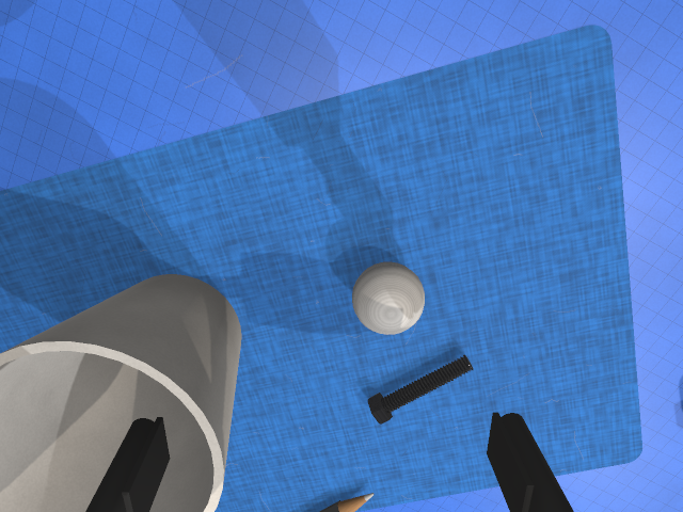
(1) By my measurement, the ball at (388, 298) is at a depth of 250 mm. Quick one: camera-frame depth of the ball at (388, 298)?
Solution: The z-distance from the camera to the ball at (388, 298) is 250 mm.
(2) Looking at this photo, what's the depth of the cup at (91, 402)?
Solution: The cup at (91, 402) has a depth from the camera of 267 mm.
